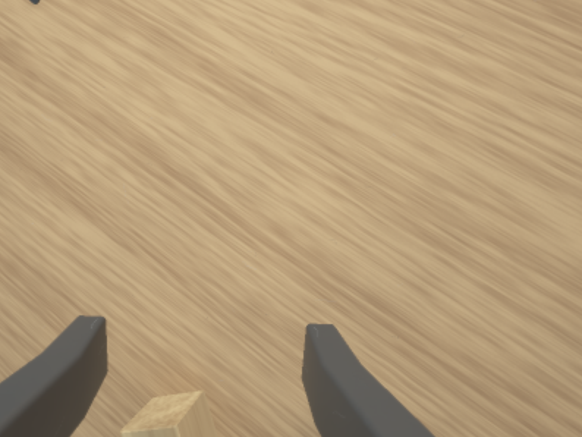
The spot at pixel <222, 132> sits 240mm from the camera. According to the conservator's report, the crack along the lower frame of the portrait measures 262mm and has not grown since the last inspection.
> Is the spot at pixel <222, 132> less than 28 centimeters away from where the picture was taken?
Yes.
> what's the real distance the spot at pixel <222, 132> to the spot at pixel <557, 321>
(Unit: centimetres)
20.7
